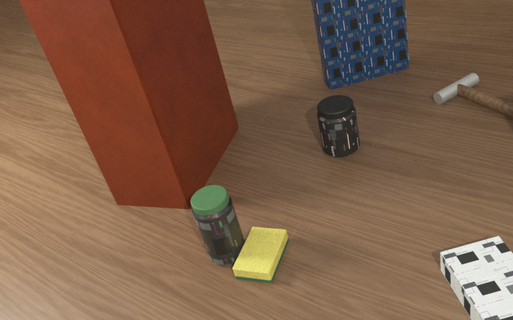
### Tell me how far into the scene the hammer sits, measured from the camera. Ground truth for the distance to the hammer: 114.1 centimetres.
The distance from the camera to the hammer is 114.1 centimetres.

